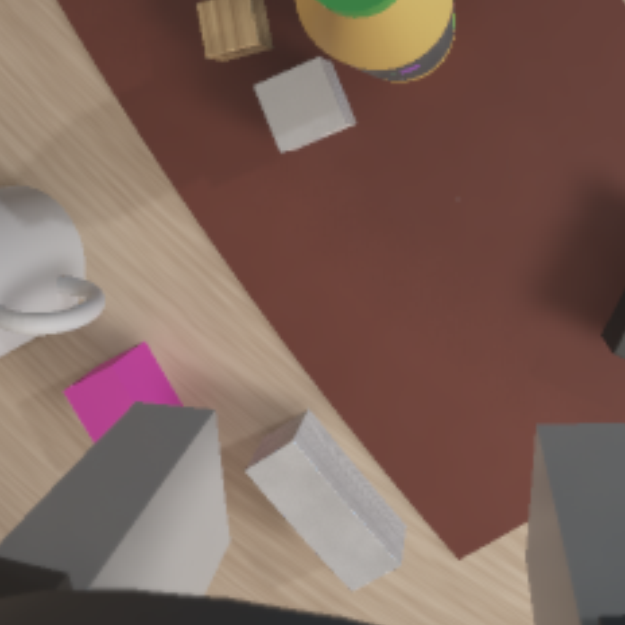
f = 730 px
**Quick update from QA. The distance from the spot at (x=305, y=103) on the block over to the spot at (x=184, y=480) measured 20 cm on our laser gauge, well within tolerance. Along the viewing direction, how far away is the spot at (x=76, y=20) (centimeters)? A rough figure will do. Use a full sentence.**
The range from the camera to the spot at (x=76, y=20) is 28 cm.

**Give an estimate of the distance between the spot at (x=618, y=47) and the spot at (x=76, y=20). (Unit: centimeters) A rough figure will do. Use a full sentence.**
Taking depth into account, the spot at (x=618, y=47) and the spot at (x=76, y=20) are 22 cm apart.

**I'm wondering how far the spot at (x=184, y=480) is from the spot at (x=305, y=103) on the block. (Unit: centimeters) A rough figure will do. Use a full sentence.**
Between the spot at (x=305, y=103) on the block and the spot at (x=184, y=480), the distance is 20 cm.

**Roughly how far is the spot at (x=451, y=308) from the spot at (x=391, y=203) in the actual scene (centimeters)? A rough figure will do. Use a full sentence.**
The 3D distance between the spot at (x=451, y=308) and the spot at (x=391, y=203) comes to 5 cm.

